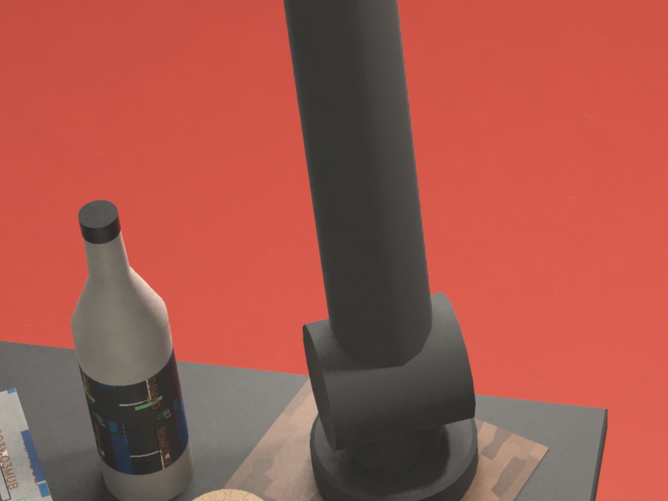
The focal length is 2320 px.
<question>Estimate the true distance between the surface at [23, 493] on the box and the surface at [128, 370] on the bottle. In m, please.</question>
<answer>0.13 metres</answer>
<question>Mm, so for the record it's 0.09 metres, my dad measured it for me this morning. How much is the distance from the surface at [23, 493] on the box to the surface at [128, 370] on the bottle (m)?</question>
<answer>0.09 metres</answer>
